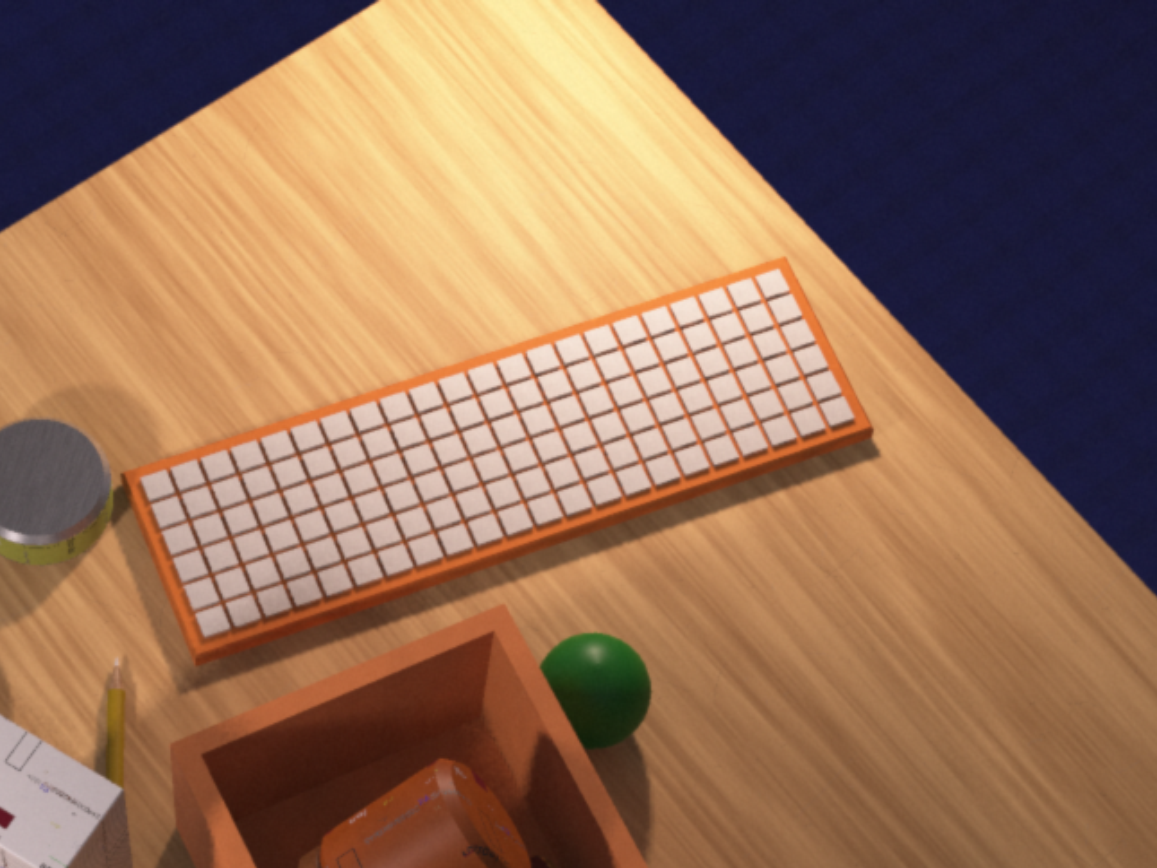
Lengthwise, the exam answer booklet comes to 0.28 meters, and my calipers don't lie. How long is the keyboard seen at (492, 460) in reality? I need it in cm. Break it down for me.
Depth ≈ 185.8 cm
Edges: (158, 569), (829, 346)
Size in pixels = √((829 − 158)² + (569 − 346)²) = 707 px
Focal length ≈ 3120 px
Actual size = depth × size in pixels ÷ focal length = 185.8 × 707 ÷ 3120 = 42.1 cm
